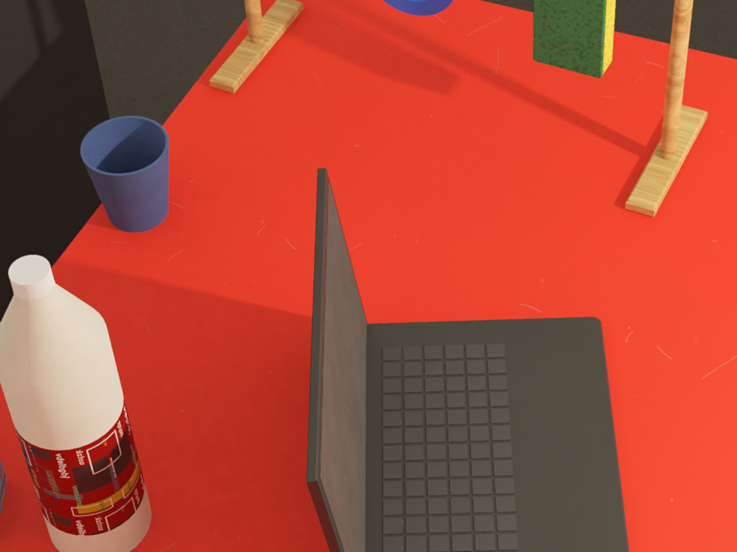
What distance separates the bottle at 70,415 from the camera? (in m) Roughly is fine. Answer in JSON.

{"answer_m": 1.3}

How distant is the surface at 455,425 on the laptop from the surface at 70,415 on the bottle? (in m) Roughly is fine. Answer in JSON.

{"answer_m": 0.4}

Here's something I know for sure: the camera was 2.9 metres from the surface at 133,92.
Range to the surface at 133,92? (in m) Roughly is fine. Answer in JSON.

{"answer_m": 2.9}

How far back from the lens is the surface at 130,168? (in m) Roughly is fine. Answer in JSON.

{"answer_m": 1.7}

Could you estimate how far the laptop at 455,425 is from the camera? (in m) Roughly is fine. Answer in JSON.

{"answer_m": 1.5}

